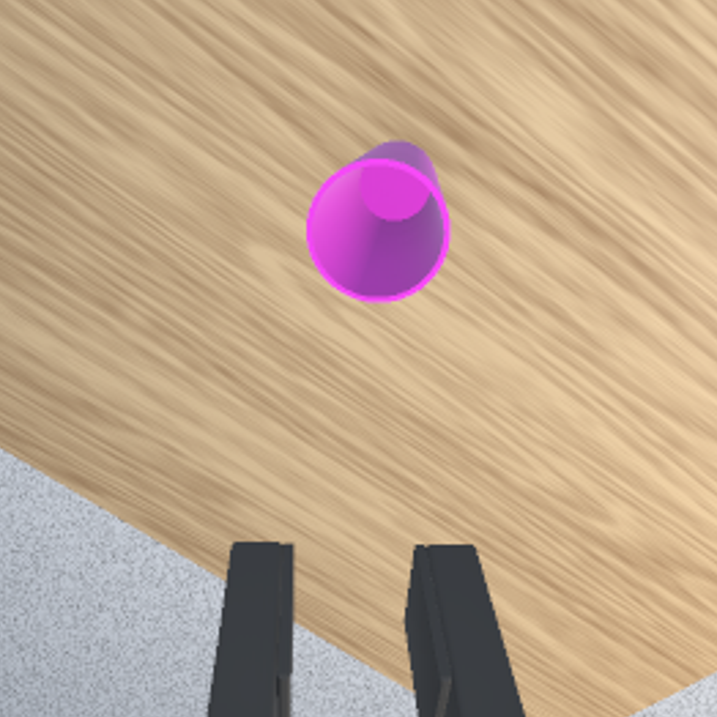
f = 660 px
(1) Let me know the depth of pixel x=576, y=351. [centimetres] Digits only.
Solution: 46.3
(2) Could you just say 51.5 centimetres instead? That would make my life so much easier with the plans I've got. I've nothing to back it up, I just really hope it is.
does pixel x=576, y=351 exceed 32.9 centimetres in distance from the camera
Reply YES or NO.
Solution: YES.
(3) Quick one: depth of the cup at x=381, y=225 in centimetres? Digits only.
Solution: 42.5
